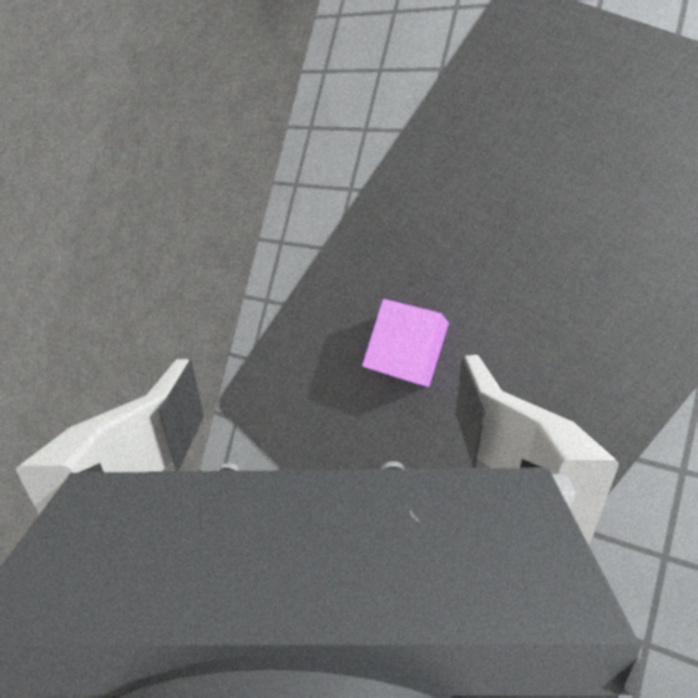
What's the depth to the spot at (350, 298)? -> 34.6 cm.
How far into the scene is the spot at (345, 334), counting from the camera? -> 34.3 cm.
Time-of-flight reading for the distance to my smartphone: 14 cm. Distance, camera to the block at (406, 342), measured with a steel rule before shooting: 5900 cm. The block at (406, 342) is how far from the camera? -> It looks closer to 29.2 cm, so I'd double-check that 5900 cm.
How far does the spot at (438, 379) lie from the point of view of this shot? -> 31.5 cm.
